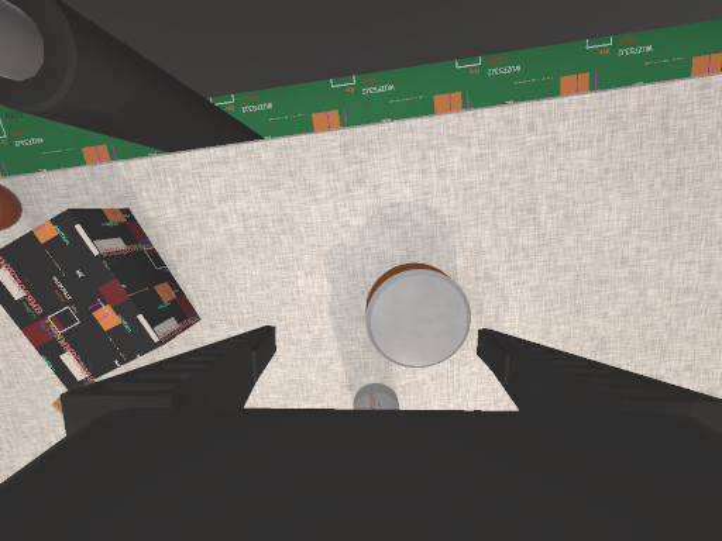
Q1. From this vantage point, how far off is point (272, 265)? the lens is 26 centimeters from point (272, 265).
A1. It's 26 centimeters, as stated.

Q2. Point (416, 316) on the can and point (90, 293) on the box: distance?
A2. It comes to 24 centimeters.

